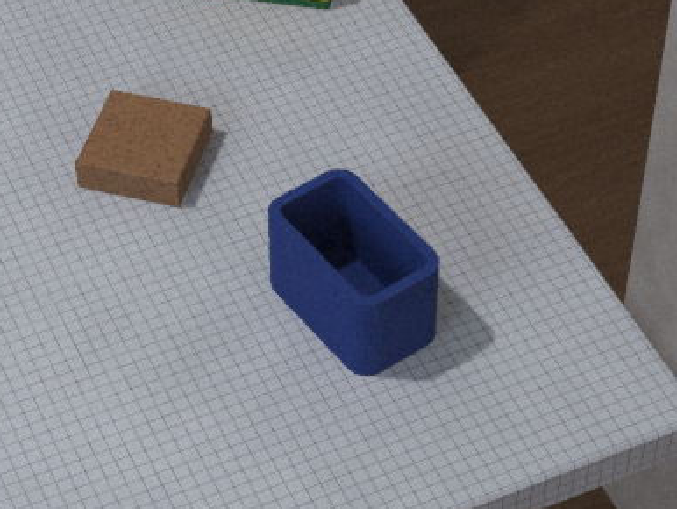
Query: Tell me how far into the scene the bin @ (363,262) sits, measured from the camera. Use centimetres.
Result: About 121.8 cm from the camera.
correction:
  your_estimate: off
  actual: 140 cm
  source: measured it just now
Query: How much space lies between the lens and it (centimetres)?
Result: Based on your figure, 140 cm.
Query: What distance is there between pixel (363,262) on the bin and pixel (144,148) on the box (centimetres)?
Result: It comes to 17.2 cm.
